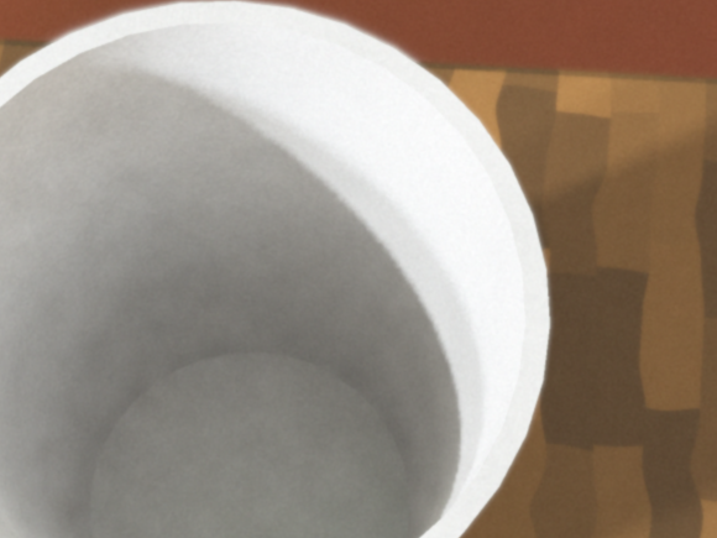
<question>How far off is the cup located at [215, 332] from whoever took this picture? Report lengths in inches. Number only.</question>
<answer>16.3</answer>
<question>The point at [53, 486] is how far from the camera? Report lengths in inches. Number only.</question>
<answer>15.3</answer>
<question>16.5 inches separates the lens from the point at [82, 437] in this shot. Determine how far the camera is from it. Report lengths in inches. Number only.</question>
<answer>16.5</answer>
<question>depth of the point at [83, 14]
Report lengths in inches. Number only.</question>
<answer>47.3</answer>
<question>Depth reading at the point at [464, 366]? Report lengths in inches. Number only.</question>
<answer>14.6</answer>
